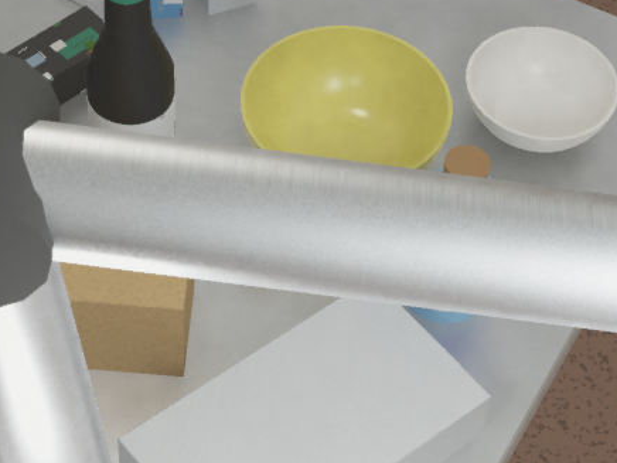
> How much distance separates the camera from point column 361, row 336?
1.138 m.
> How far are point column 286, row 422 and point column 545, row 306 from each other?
0.586 m.
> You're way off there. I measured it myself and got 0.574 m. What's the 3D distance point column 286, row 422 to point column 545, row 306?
0.574 m.
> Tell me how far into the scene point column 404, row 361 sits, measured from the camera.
1.104 m.
